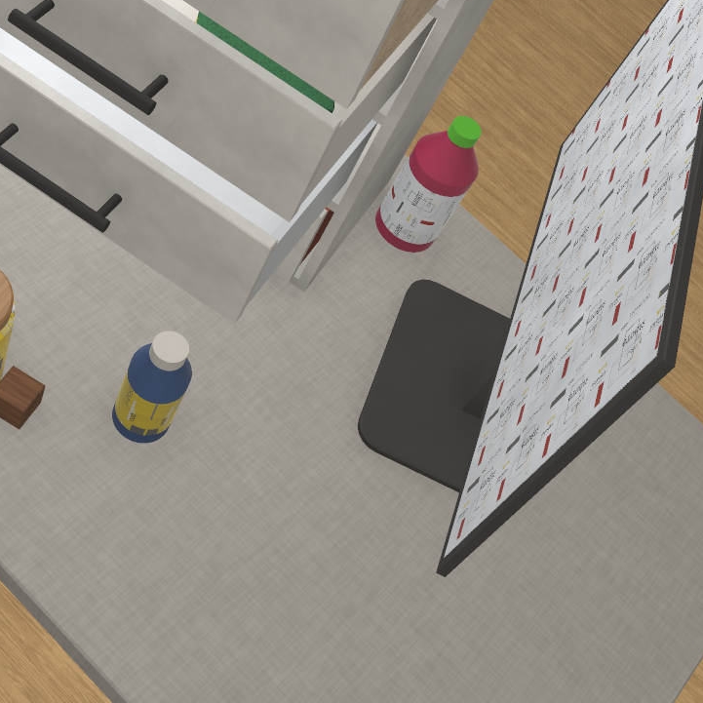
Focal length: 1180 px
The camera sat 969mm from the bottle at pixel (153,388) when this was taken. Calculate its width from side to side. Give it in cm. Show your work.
Depth = 96.9 cm (given)
Edge pixels: (125, 374), (182, 399)
Span in pixels = sqrt((182 - 125)^2 + (399 - 374)^2) = 62 px
Real span = depth * span in pixels / focal length = 96.9 * 62 / 1180 = 5.1 cm
